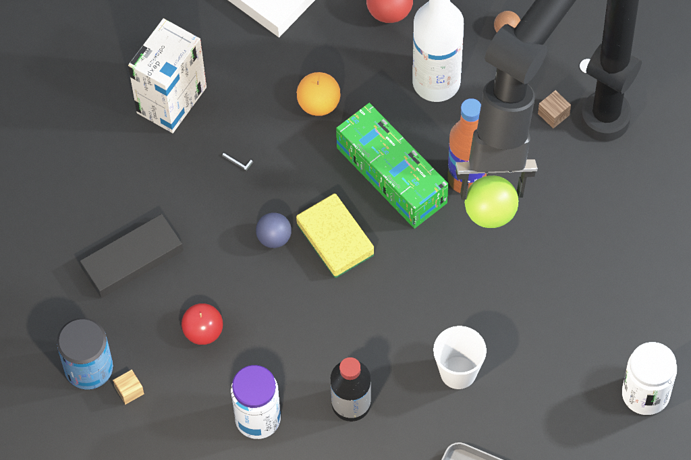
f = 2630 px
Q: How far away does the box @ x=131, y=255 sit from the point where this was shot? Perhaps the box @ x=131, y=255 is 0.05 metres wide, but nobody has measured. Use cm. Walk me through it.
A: Real size ≈ 6.6 cm
Edges: (121, 237), (142, 273)
Size in the image = √((142 − 121)² + (273 − 237)²) = 42 px
Depth = focal length × real size / size in the image = 2630 × 6.6 / 42 = 413.3 cm
